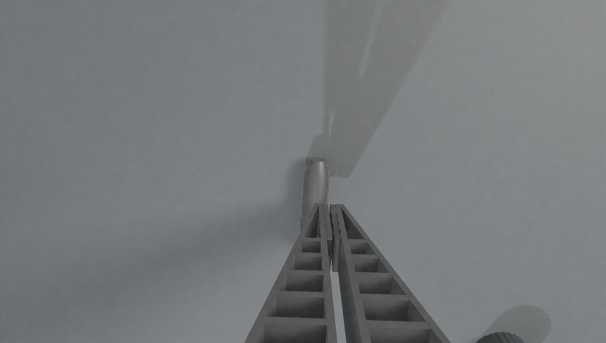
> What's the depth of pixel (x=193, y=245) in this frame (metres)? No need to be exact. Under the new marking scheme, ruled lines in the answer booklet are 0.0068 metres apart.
0.16
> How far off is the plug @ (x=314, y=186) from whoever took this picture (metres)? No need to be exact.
0.14
